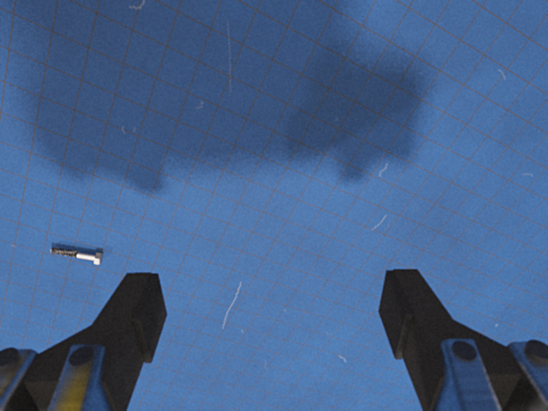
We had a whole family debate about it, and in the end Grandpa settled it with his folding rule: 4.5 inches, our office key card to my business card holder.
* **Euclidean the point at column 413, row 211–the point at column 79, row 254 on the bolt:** 5.4 inches.
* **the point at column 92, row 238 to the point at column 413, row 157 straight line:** 5.2 inches.
